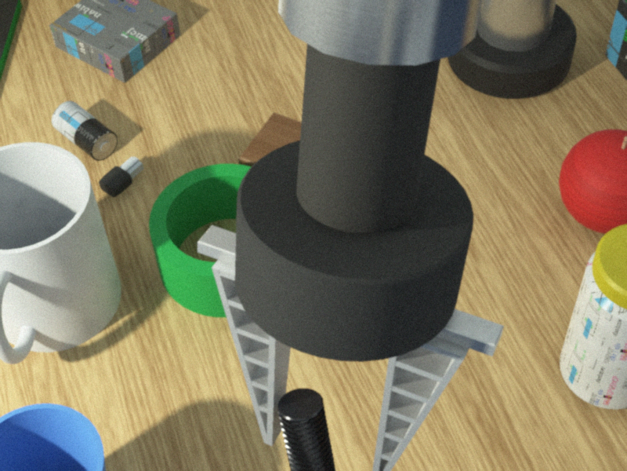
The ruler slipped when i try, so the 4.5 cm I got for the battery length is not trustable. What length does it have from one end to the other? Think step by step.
Distance from the camera ~ 80.8 cm
Edges: (57, 108), (112, 152)
Size in the image = sqrt((112 - 57)**2 + (152 - 108)**2) = 70 px
Focal length ~ 1040 px
Real size = distance from the camera * size in the image / focal length = 80.8 * 70 / 1040 = 5.4 cm
